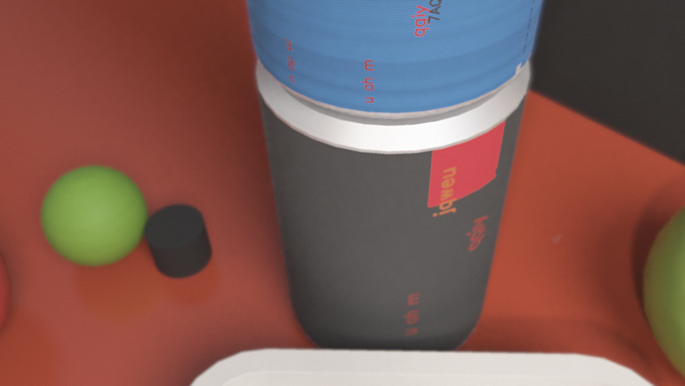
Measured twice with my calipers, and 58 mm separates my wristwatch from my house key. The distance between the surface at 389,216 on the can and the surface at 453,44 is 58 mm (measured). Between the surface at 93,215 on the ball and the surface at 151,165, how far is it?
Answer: ~82 mm
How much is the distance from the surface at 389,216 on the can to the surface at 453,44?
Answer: 58 mm
